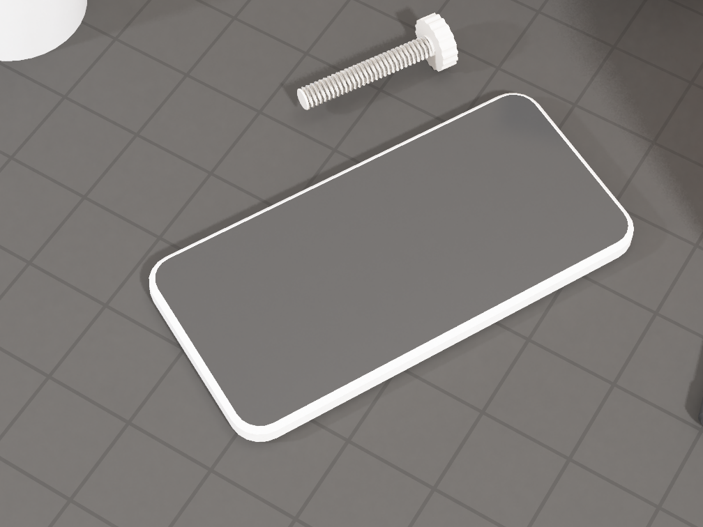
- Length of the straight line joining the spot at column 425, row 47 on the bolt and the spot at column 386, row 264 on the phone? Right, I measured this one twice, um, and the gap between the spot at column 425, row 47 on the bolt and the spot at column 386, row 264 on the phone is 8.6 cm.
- That's given as 8.6 cm.
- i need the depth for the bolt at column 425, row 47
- 59.3 cm from the camera.
